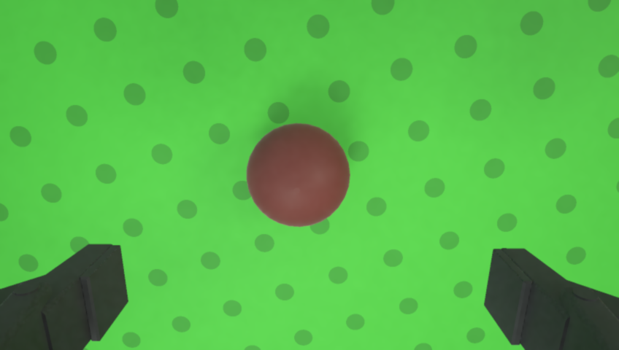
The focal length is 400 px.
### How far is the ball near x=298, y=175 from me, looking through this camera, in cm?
14.4 centimetres.

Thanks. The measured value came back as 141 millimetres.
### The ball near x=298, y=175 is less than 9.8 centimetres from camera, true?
No.

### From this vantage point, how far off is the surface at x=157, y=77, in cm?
17.2 centimetres.

